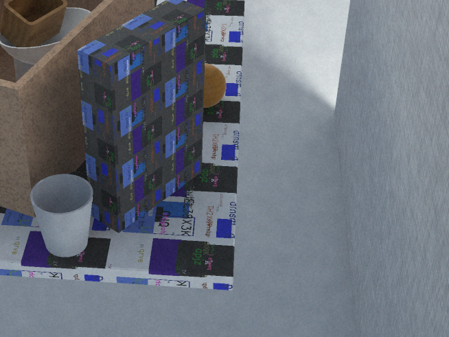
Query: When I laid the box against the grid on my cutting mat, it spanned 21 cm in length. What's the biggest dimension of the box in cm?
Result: 21 cm
